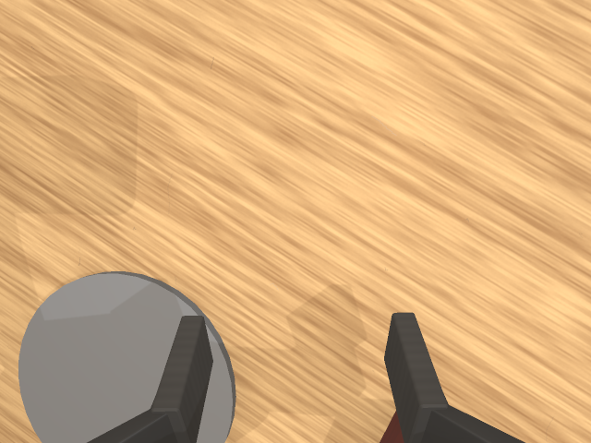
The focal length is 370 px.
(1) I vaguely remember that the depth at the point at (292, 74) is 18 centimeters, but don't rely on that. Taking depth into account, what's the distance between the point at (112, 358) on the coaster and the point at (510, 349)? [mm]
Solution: ~146mm
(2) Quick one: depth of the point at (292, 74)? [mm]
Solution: ~128mm
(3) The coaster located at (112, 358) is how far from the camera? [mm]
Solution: ~146mm
